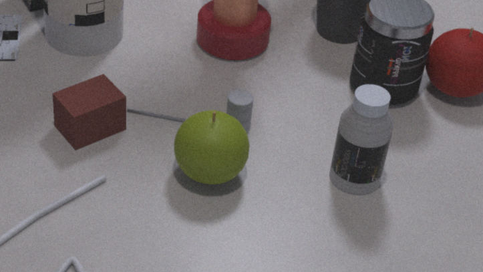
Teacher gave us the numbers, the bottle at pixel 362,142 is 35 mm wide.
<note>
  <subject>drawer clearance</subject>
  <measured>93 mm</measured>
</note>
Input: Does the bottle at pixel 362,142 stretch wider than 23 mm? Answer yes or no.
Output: yes
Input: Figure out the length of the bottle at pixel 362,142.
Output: 83 mm
